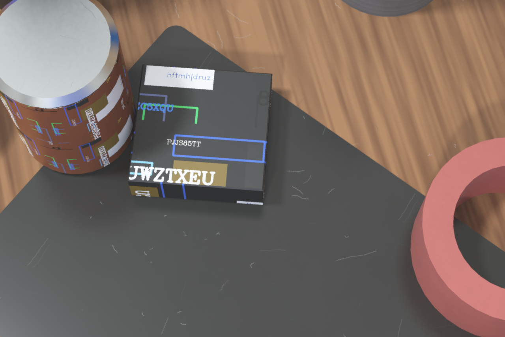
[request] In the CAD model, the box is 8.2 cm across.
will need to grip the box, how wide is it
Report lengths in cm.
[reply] In reality, the box is 8.2 cm wide.
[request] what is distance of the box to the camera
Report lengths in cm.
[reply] Seen from the camera, the box lies at a depth of 66.7 cm.
